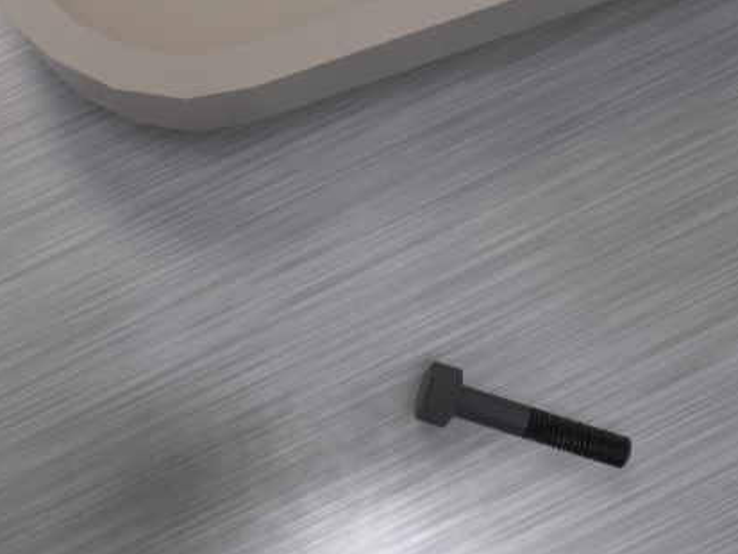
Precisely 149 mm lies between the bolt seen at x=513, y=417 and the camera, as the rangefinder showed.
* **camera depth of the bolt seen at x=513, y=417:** 149 mm
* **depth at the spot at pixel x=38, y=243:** 150 mm
